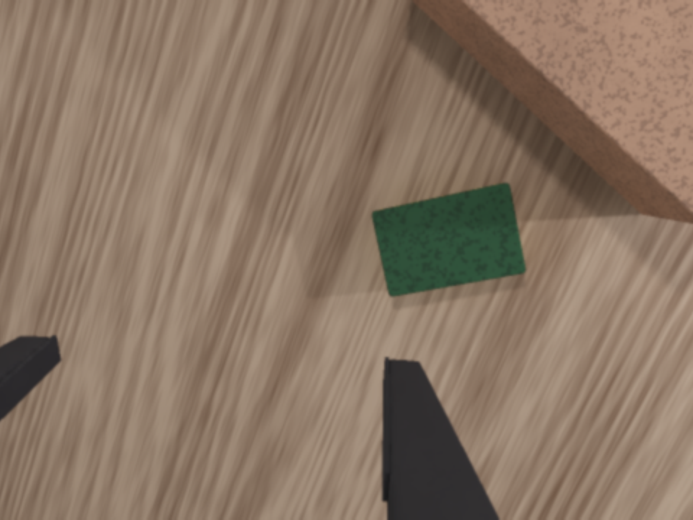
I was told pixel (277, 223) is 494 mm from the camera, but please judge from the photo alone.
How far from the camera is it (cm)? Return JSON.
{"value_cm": 39.1}
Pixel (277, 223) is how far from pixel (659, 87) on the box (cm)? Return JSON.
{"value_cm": 24.8}
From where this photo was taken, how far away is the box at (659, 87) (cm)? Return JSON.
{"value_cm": 23.5}
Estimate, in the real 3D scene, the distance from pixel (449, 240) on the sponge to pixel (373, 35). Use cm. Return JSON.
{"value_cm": 14.5}
